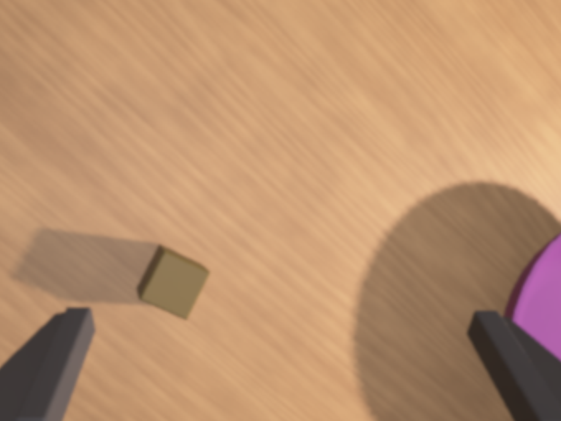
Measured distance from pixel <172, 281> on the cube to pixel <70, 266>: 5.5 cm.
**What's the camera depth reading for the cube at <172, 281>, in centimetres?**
22.1 cm.

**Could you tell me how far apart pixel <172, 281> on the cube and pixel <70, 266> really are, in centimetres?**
5.5 cm.

